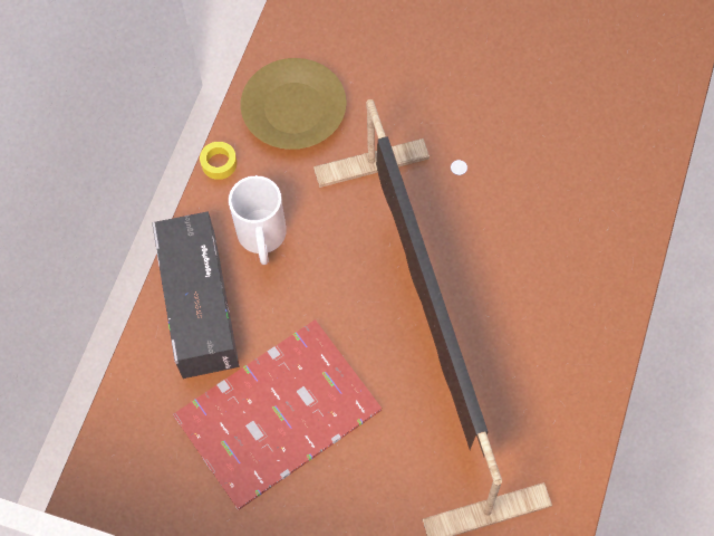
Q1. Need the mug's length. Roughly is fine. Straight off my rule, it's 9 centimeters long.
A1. 9 centimeters.

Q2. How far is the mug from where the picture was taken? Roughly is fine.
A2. About 148 centimeters.

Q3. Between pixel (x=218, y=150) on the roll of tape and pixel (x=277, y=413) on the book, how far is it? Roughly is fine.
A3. About 34 centimeters.

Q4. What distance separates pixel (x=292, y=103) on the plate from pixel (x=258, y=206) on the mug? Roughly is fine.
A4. About 15 centimeters.

